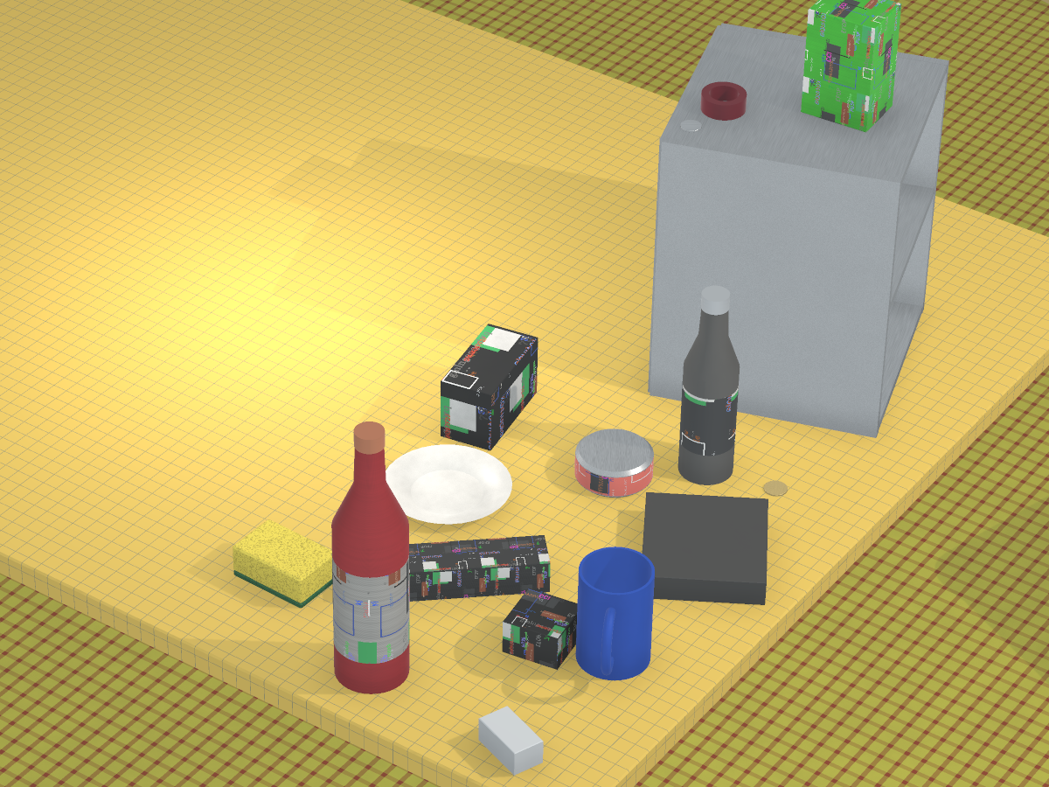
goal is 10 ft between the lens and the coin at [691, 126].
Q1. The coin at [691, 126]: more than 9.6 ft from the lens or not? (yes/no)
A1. yes

